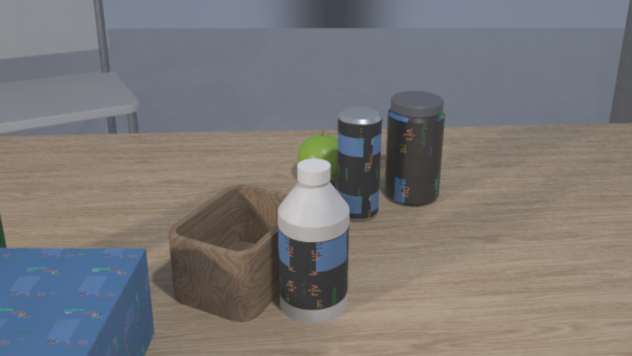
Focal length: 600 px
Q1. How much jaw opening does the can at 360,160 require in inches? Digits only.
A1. 2

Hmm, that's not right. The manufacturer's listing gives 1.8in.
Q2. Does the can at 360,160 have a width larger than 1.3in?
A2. yes

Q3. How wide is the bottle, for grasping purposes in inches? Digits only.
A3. 2.2

